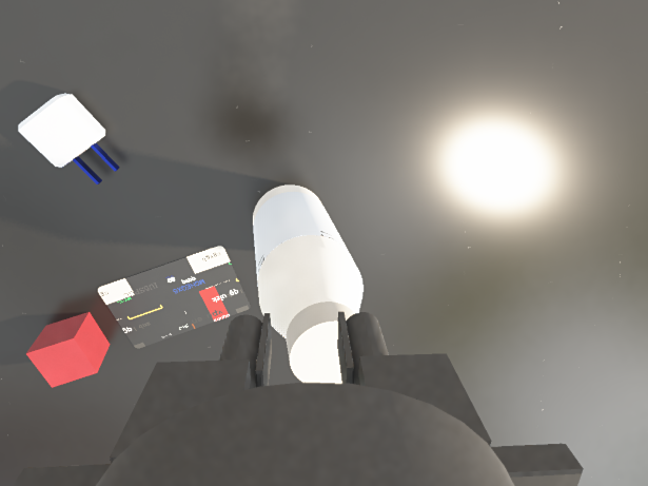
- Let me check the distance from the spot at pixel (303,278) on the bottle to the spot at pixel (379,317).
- I get 17 cm.
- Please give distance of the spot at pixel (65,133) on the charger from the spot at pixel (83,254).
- roughly 8.1 cm
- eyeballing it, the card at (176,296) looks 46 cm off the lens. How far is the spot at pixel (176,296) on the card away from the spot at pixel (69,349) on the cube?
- I get 6.8 cm.
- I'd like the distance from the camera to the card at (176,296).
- About 28.3 cm from the camera.
